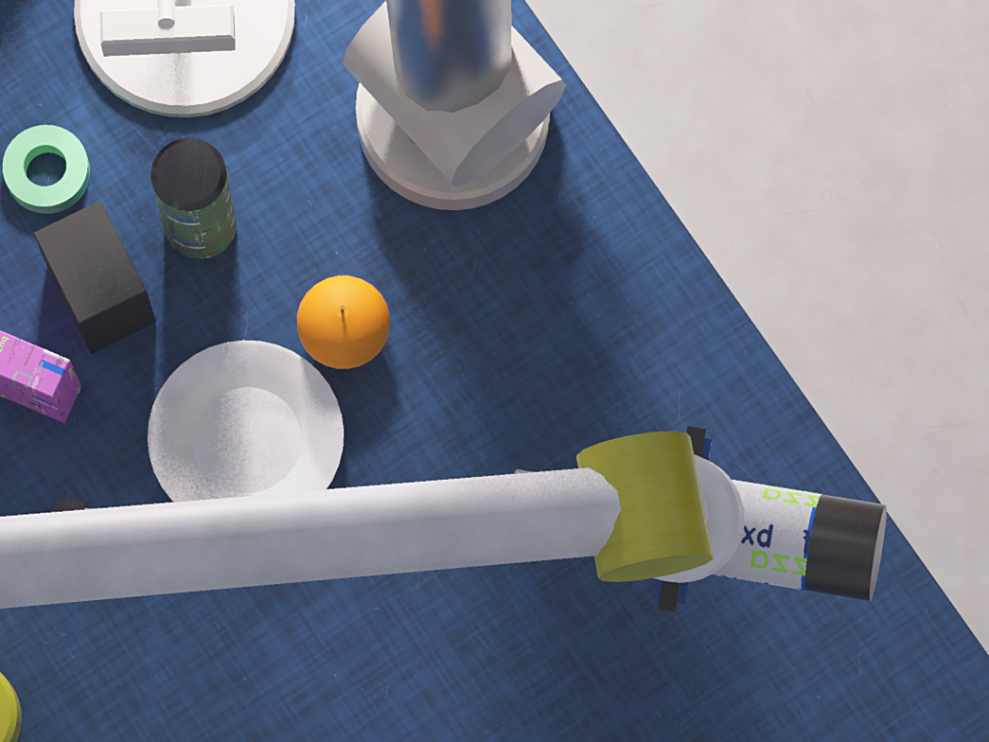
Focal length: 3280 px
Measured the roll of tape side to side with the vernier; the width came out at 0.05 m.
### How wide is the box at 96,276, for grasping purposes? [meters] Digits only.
0.04

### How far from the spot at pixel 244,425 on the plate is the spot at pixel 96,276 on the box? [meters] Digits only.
0.13

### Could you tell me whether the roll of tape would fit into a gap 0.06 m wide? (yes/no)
yes

